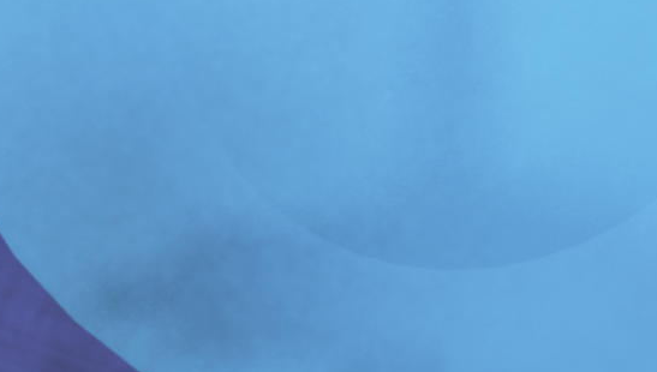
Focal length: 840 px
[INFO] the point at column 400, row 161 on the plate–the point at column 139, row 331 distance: 81 mm
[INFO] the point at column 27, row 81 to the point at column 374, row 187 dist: 89 mm
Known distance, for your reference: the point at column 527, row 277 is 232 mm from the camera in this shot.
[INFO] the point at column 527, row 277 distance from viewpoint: 232 mm
